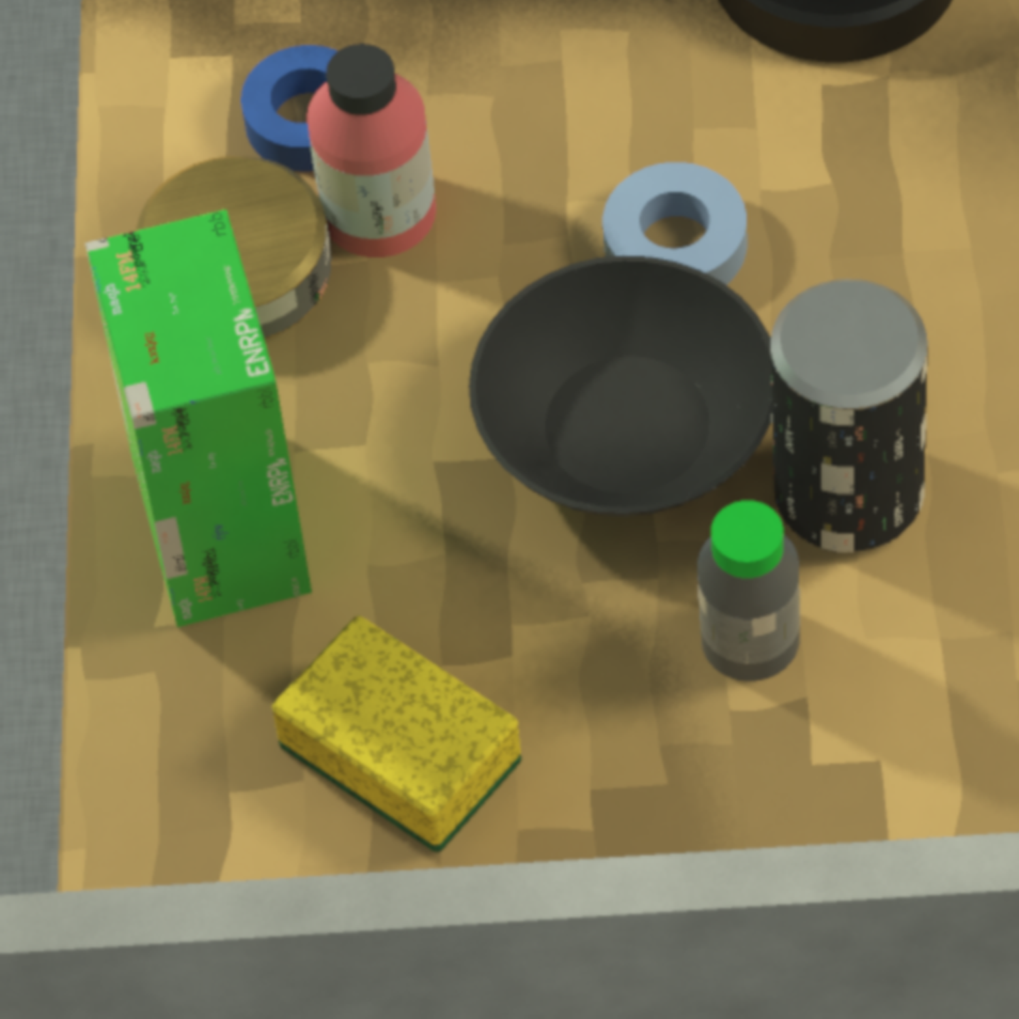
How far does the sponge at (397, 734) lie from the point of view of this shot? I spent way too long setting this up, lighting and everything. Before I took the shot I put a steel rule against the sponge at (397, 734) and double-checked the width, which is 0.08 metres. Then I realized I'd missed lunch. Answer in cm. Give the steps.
Physical size = 8.0 cm (from the question)
Endpoints: (354, 796), (439, 669)
Size in the image = sqrt((439 - 354)^2 + (796 - 669)^2) = 153 px
Focal length ≈ 4950 px
Depth = focal length * physical size / size in the image = 4950 * 8.0 / 153 = 258.8 cm
